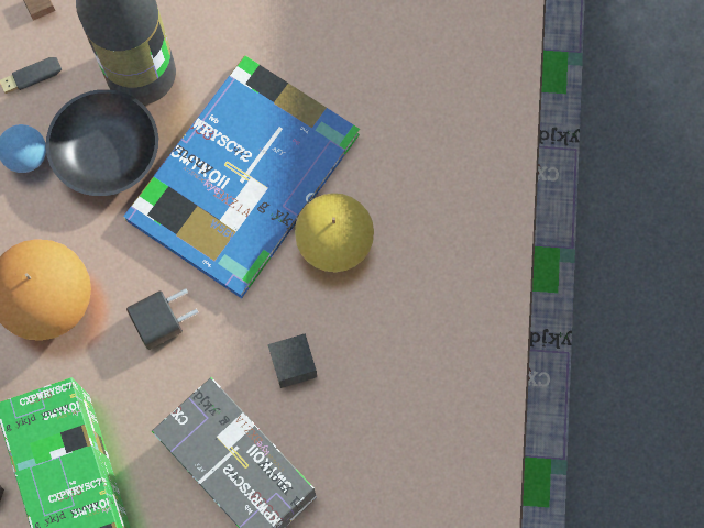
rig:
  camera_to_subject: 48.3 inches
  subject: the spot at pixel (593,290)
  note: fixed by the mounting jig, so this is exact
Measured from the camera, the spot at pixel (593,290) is 48.3 inches away.
